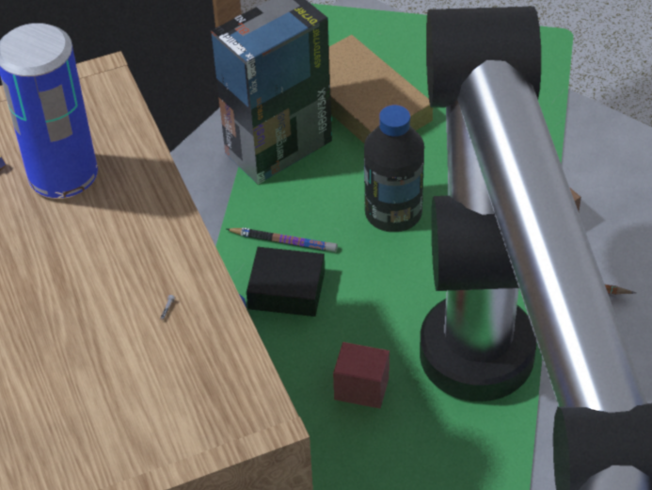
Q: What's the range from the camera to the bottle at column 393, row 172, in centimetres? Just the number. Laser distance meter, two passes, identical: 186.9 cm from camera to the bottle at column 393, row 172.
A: 186.9
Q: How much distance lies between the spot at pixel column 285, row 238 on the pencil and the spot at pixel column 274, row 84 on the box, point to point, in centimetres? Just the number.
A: 20
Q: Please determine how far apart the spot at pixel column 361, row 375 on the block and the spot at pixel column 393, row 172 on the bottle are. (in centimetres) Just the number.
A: 27.9
